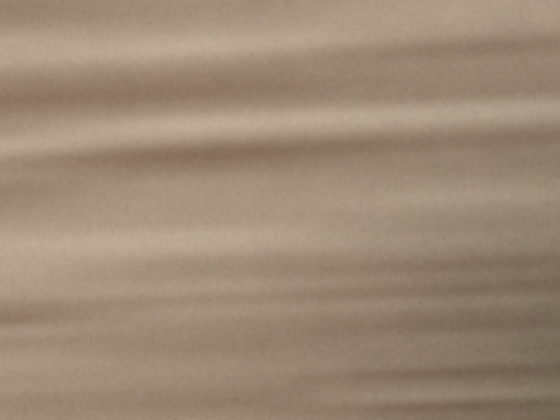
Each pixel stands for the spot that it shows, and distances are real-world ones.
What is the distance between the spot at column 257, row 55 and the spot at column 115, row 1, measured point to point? ~1.1 cm
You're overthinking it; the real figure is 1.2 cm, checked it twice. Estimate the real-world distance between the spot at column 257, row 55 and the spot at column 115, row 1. 1.2 cm
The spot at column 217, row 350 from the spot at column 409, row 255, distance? ~2 cm
